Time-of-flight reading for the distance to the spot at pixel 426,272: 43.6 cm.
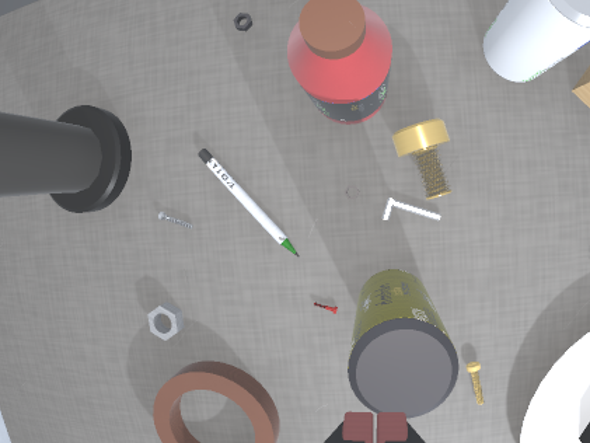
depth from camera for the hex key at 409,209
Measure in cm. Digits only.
42.8

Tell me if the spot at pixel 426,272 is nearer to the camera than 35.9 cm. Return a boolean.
false

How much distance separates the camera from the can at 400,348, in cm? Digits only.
26.3

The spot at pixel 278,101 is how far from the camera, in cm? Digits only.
45.1

